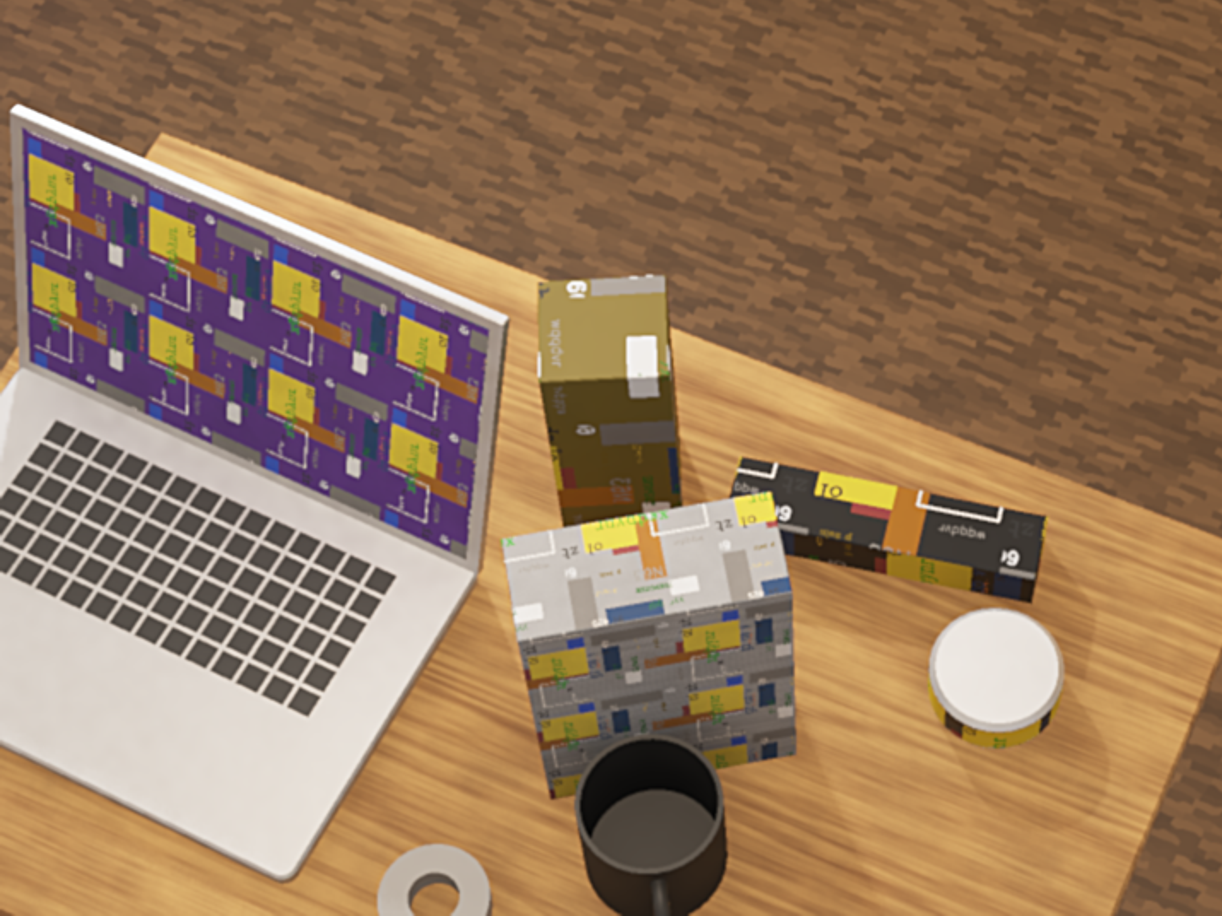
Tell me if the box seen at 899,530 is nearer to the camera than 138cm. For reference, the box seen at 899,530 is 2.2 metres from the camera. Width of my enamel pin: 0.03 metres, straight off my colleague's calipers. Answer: no
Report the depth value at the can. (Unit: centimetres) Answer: approximately 214cm
